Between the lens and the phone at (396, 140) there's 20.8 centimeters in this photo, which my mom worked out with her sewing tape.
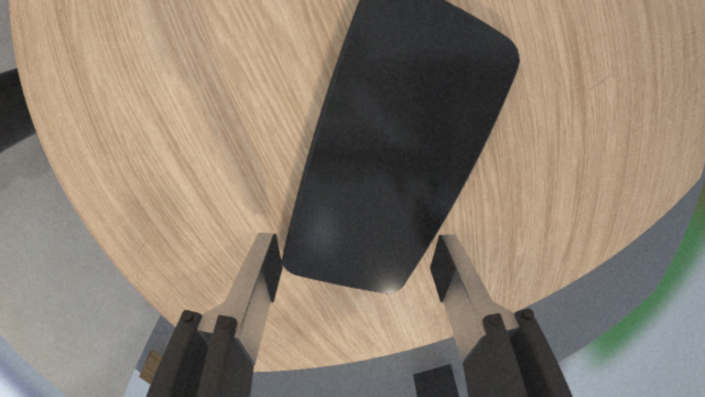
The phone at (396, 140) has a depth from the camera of 20.8 centimeters.
